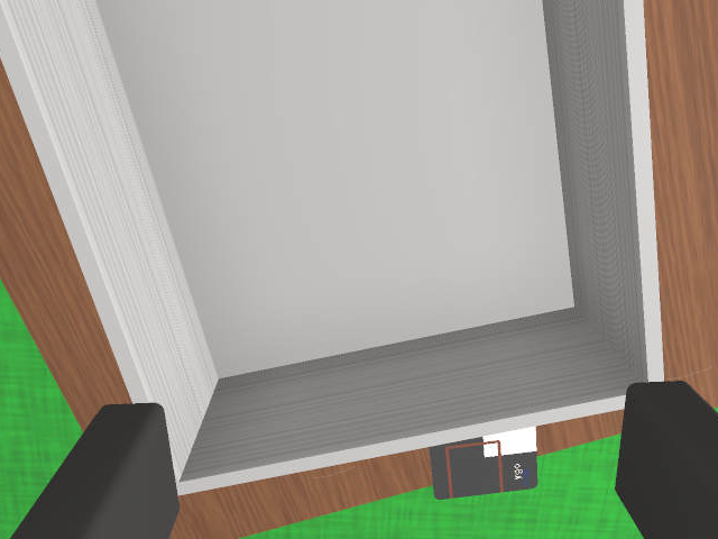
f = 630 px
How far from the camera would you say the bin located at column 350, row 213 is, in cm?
about 27.2 cm
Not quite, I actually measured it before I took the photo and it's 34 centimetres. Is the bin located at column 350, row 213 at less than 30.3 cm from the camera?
no
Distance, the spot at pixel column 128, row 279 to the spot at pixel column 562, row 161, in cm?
about 22.2 cm
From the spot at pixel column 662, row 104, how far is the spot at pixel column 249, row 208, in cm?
about 22.5 cm
